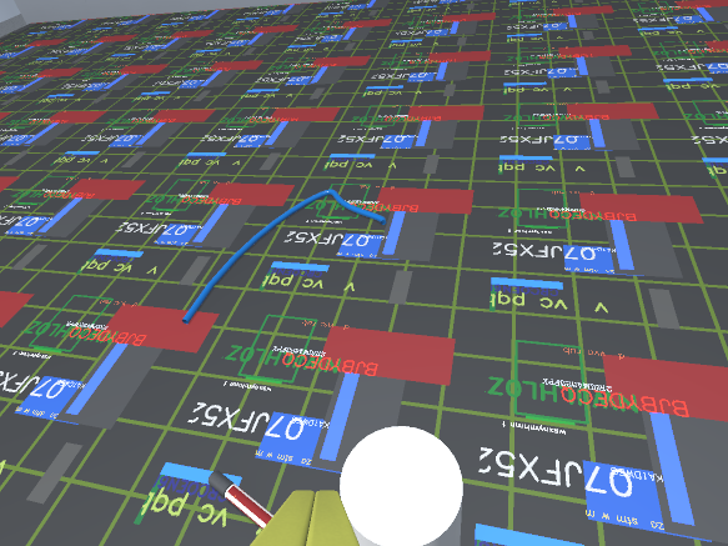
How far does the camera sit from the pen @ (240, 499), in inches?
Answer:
About 8.6 in from the camera.
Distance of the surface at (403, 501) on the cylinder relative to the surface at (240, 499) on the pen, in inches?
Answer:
I'd say 3.7 in.
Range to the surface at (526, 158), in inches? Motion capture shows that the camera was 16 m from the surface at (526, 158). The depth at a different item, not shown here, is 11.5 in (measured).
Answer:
About 16.2 in, going by the photo. Is 16 m a typo?
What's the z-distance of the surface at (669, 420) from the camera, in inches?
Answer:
Its depth is about 9.1 in.
